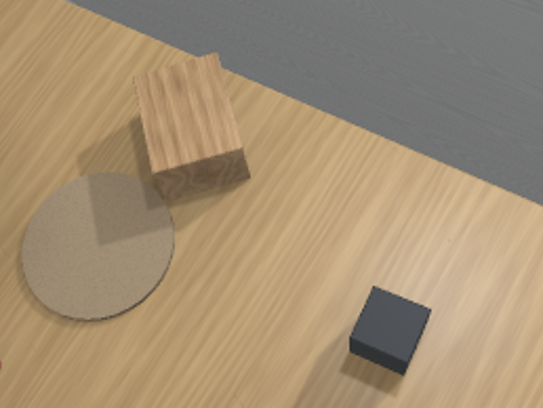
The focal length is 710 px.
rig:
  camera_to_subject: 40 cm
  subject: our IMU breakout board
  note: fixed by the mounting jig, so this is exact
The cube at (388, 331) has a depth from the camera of 33.2 cm.
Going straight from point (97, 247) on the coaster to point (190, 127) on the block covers 8.6 cm.
